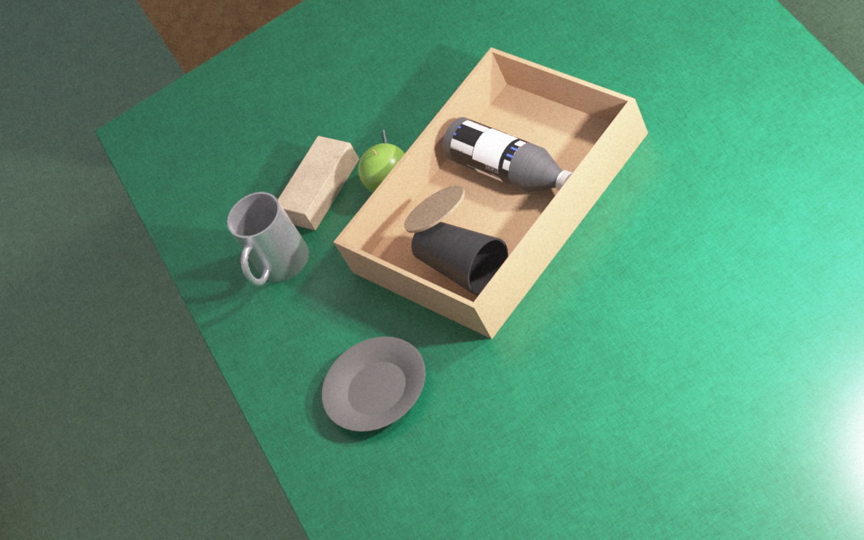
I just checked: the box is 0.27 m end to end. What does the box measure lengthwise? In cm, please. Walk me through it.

Actual size ≈ 27.0 cm (as stated)
No estimate is needed, so the answer is 27.0 cm.
